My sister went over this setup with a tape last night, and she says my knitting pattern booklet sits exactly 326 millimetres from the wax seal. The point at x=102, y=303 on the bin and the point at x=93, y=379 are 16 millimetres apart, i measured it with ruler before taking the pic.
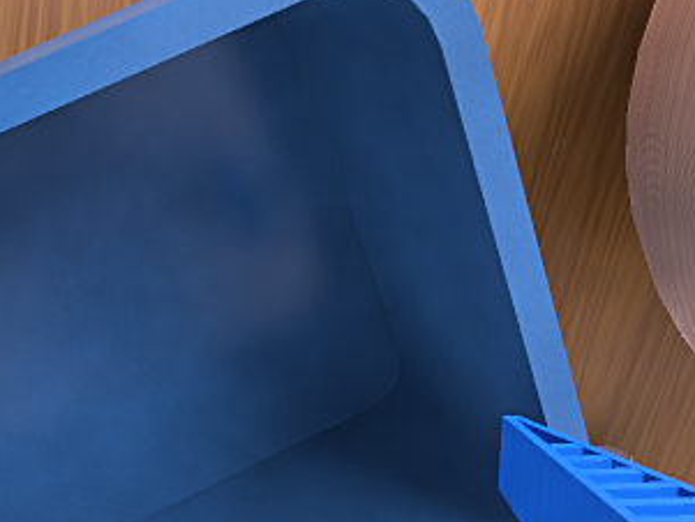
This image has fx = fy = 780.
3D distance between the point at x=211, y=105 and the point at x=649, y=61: 73 millimetres
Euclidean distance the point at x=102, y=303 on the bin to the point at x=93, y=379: 16 millimetres
